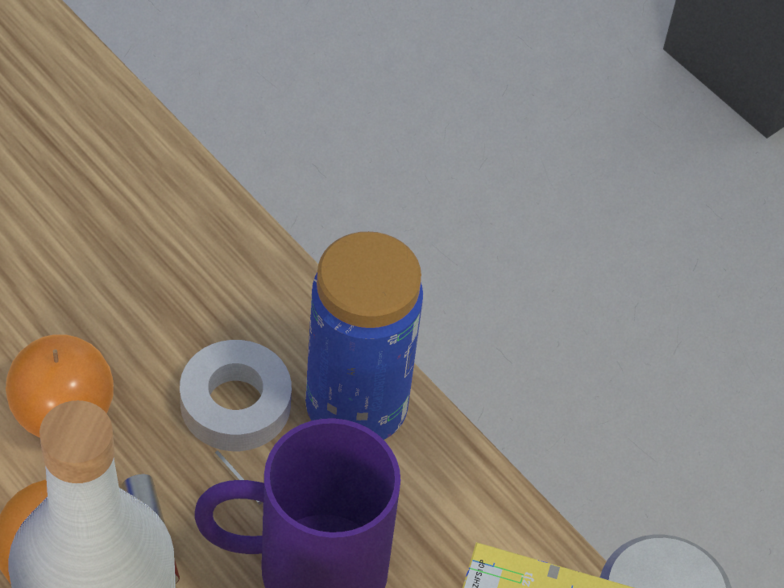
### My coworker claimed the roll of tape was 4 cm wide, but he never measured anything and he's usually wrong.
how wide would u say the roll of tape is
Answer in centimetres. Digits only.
6.4

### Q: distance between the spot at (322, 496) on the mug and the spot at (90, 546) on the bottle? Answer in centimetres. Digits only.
27.4

